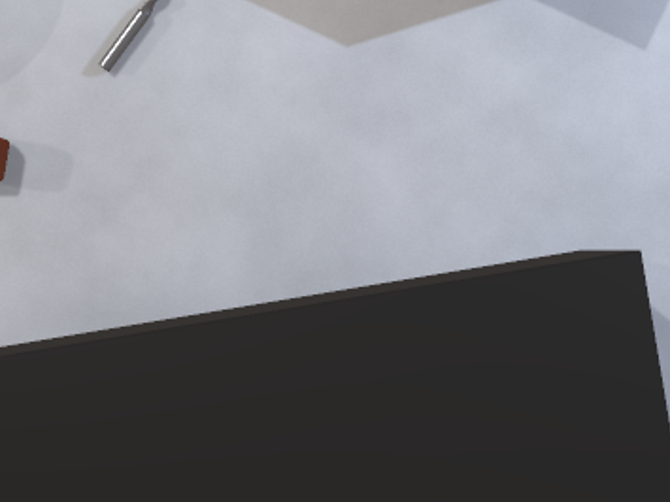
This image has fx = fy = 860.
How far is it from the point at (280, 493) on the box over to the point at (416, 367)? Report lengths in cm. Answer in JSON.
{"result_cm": 5.7}
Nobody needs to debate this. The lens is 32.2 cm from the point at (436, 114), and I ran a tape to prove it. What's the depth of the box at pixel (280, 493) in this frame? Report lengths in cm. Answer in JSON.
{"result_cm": 26.2}
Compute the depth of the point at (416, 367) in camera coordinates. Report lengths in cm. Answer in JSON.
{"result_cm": 26.3}
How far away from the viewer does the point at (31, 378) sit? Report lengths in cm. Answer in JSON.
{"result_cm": 26.2}
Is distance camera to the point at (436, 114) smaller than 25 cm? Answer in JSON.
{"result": false}
